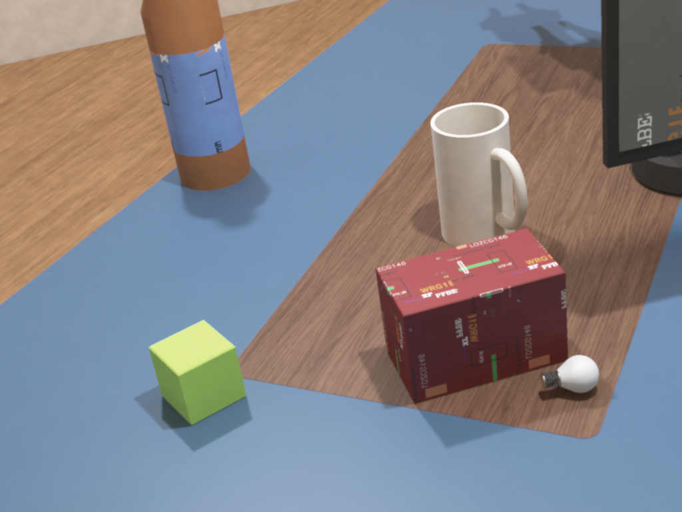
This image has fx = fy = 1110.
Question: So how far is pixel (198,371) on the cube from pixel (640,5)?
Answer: About 40.2cm.

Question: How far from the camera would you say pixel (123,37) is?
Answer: Somewhere near 439.8cm.

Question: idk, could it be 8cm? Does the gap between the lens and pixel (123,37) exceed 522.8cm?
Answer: No.

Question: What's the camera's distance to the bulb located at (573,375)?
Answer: That's 79cm.

